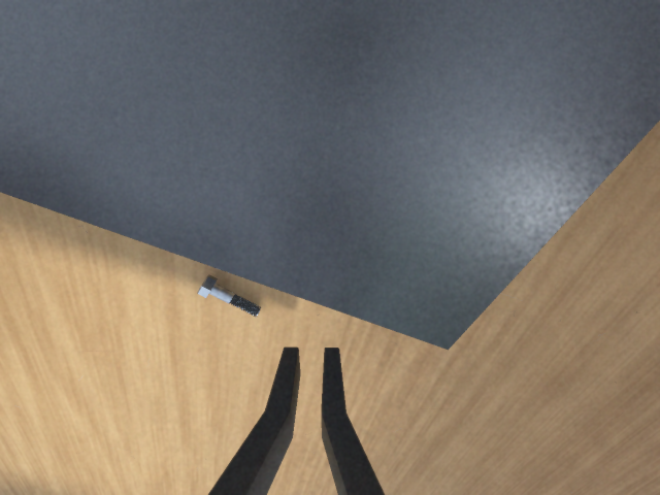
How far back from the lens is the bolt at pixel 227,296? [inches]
5

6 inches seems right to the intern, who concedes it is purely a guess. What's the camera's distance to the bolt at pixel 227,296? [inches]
5

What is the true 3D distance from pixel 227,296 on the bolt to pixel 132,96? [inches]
3

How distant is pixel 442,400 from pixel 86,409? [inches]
7.9

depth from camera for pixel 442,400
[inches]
6.5

